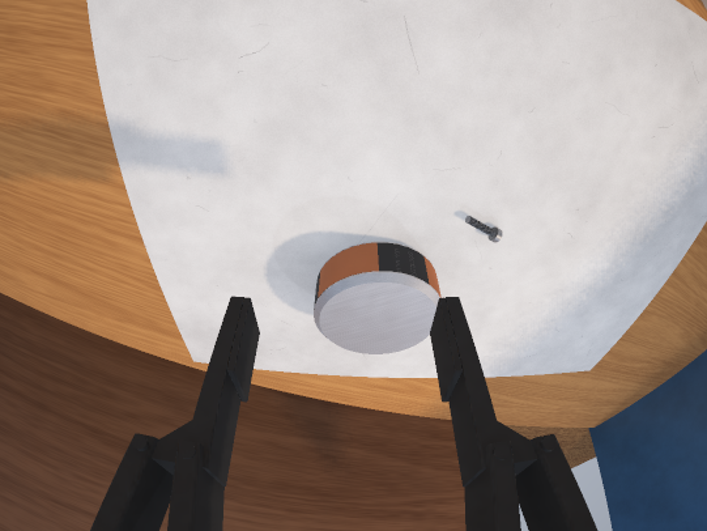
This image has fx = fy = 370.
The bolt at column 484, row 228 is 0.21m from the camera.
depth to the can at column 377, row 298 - 0.21m
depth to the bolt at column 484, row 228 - 0.21m
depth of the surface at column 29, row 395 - 0.44m
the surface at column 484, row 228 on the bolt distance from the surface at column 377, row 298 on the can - 0.08m
